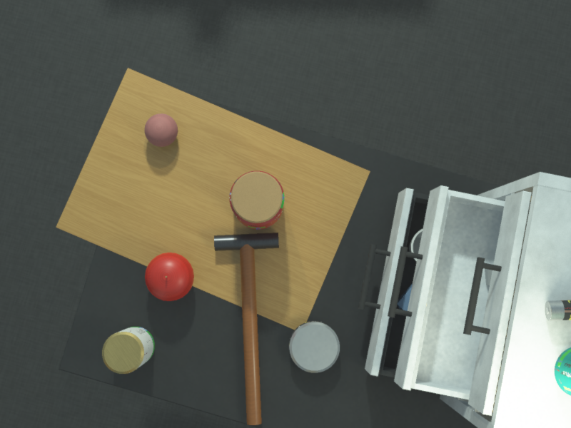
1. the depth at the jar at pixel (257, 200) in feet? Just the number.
4.1
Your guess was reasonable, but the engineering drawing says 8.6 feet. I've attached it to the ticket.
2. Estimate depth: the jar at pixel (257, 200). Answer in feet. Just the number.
8.6
